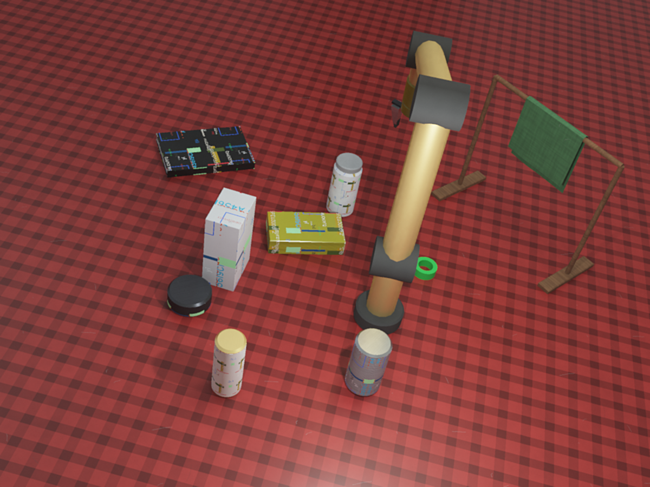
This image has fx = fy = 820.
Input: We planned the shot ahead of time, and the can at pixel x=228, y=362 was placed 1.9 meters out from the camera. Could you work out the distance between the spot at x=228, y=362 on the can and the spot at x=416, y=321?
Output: 0.61 meters.
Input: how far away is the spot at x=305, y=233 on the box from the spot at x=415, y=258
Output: 0.44 meters.
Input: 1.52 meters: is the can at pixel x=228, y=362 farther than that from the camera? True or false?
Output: True.
